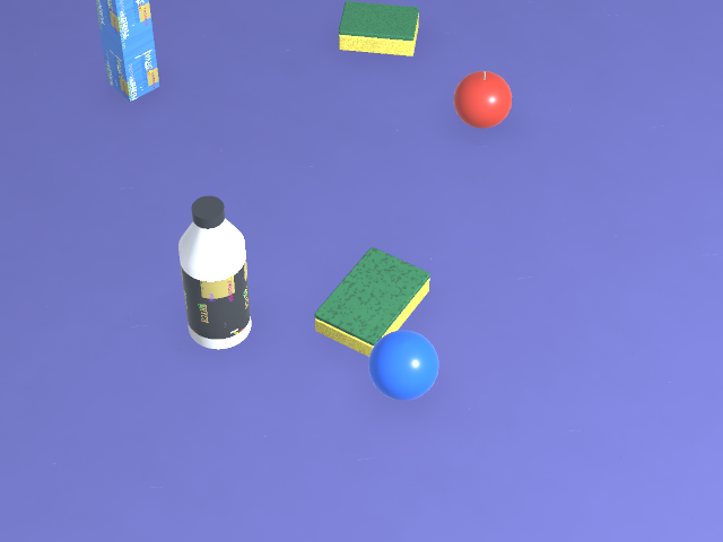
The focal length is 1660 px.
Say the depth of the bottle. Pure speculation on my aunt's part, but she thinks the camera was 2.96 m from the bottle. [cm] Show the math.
Actual size ≈ 6.0 cm
Edge pixels: (182, 275), (246, 269)
Apparent size = √((246 - 182)² + (275 - 269)²) = 64 px
Distance = focal length × actual size / apparent size = 1660 × 6.0 / 64 = 155.6 cm
